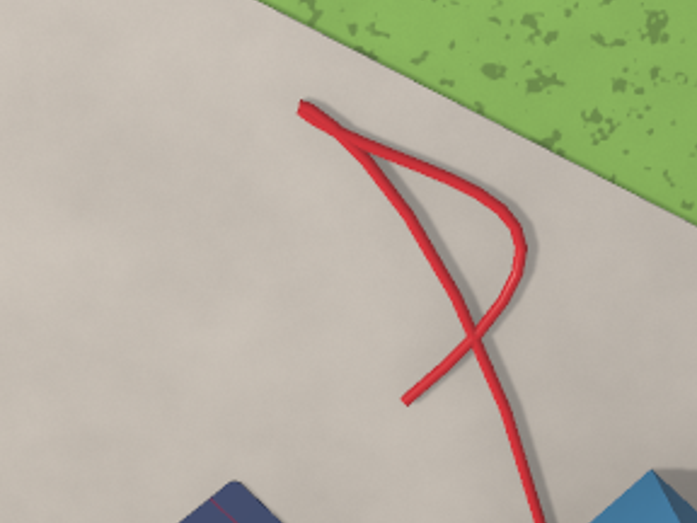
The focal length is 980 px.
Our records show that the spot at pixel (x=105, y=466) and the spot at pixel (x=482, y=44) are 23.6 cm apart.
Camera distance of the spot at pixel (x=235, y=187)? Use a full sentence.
The spot at pixel (x=235, y=187) has a depth from the camera of 38.7 cm.
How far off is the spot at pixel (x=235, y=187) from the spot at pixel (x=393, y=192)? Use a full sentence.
Taking depth into account, the spot at pixel (x=393, y=192) and the spot at pixel (x=235, y=187) are 6.2 cm apart.
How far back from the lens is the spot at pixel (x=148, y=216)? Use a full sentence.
The spot at pixel (x=148, y=216) has a depth from the camera of 39.2 cm.
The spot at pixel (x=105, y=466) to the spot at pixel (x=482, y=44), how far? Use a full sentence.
As the crow flies, the spot at pixel (x=105, y=466) to the spot at pixel (x=482, y=44) is 23.6 cm.
